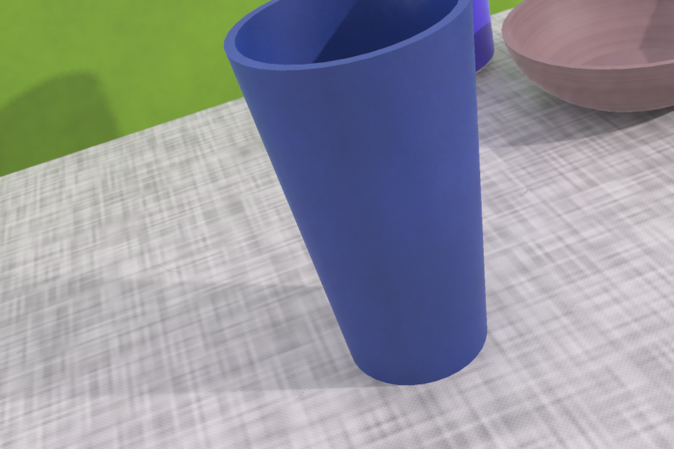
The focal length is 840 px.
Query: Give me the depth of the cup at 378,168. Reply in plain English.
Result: It's roughly 21.1 centimeters from the lens.
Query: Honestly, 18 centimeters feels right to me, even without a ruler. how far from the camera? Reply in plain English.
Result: 21.1 centimeters or so.
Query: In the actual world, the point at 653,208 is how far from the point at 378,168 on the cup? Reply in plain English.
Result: I'd say 14.5 centimeters.
